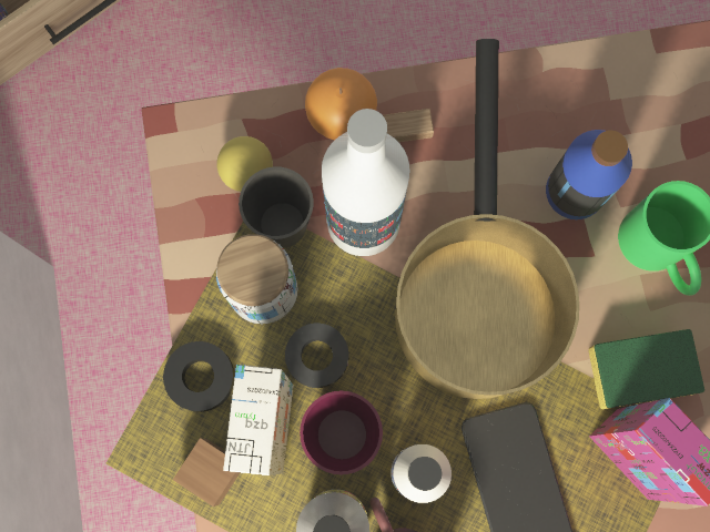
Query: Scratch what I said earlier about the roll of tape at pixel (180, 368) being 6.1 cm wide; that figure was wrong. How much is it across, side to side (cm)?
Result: 6.7 cm.
